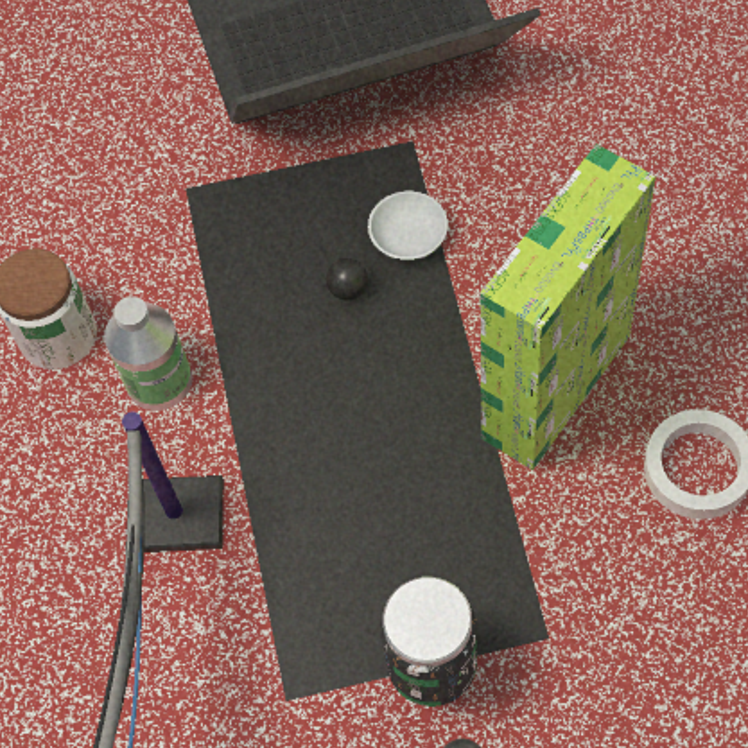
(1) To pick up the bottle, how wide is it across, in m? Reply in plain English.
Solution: The bottle measures 0.06m across.
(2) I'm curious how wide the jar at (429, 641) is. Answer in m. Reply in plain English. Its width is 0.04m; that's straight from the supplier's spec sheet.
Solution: The true width of the jar at (429, 641) is 0.04m.
